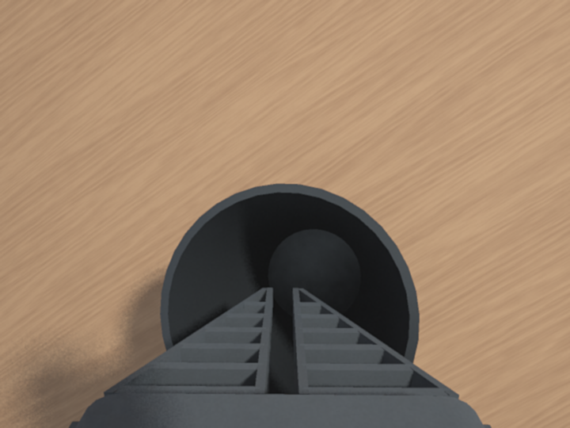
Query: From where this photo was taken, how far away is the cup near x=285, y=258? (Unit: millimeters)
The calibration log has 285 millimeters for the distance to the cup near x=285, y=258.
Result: 285 millimeters
